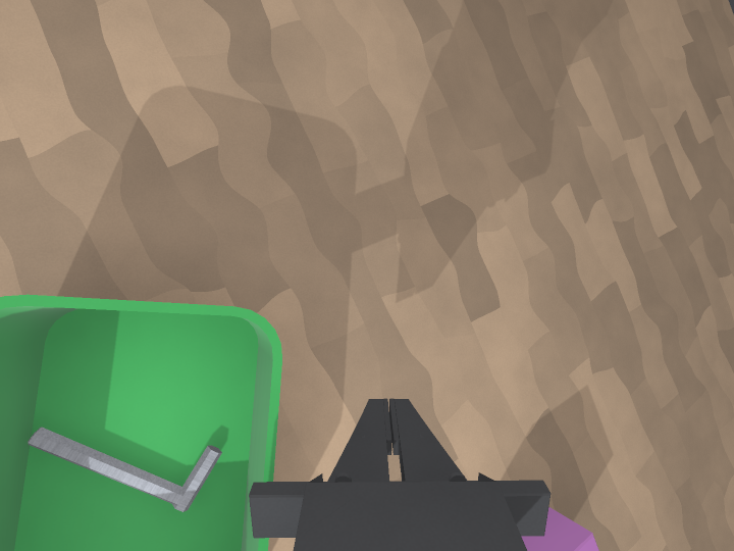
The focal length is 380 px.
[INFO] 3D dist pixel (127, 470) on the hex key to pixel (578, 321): 279mm.
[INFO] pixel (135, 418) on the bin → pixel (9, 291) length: 74mm.
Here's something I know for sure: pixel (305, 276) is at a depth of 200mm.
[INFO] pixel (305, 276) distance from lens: 200mm.
